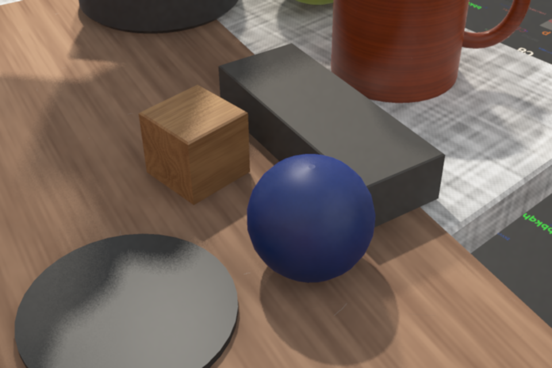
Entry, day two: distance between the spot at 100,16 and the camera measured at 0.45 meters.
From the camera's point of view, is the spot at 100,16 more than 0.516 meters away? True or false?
False
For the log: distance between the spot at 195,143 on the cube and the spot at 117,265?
0.057 meters
